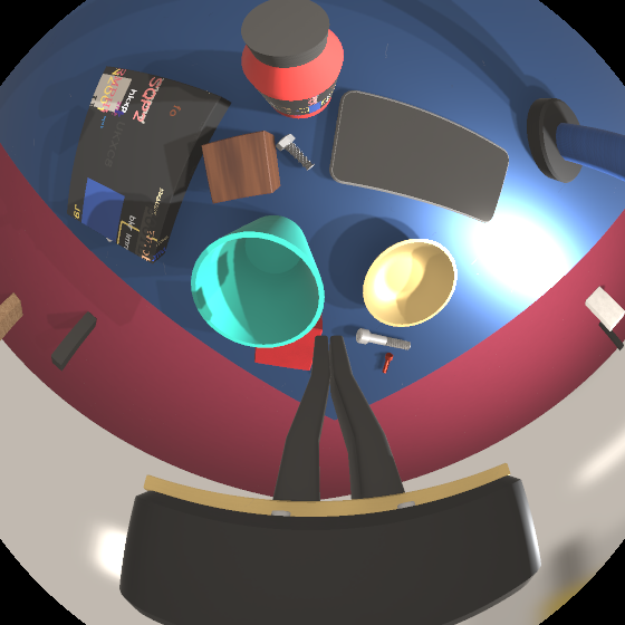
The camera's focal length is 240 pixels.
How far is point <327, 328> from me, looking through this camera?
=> About 25.1 cm.
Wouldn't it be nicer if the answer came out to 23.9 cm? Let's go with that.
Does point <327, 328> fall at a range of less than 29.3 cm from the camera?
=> Yes.
